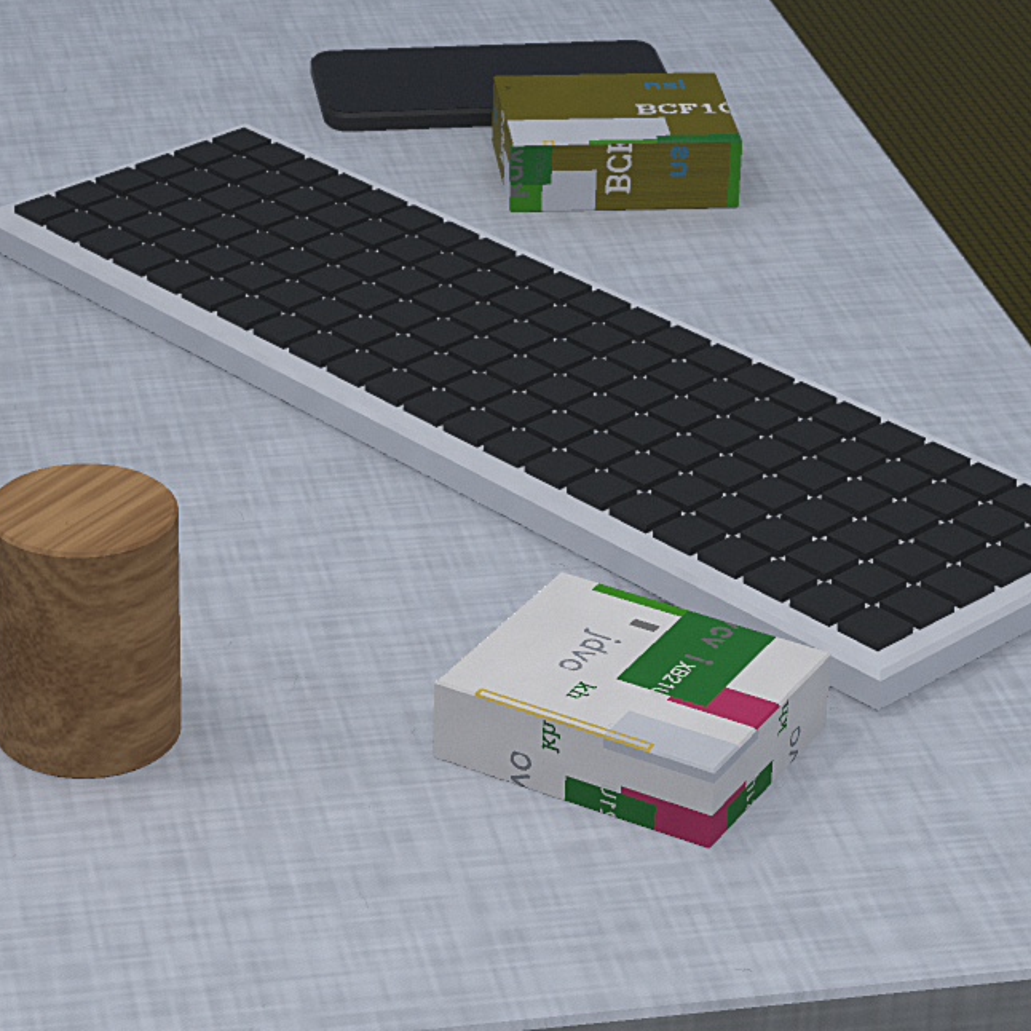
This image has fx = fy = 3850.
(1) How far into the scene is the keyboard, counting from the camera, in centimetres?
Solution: Roughly 126.8 cm
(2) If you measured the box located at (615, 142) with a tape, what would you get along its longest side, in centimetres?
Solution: Roughly 9.3 cm
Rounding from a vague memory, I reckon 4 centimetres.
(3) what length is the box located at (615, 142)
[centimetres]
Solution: Roughly 9.3 cm
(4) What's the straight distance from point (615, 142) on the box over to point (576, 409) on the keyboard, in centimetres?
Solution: Roughly 19.8 cm
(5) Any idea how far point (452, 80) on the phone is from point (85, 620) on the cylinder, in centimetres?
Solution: Roughly 51.8 cm
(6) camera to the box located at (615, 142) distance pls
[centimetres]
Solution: Roughly 143.6 cm
